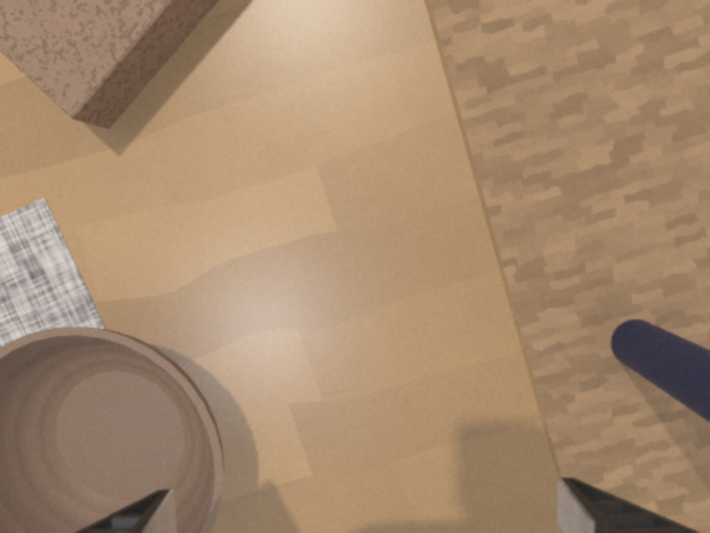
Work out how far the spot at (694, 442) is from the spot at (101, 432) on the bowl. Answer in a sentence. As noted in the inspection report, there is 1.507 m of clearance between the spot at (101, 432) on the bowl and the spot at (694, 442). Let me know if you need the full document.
No need to estimate: it's 1.507 m.
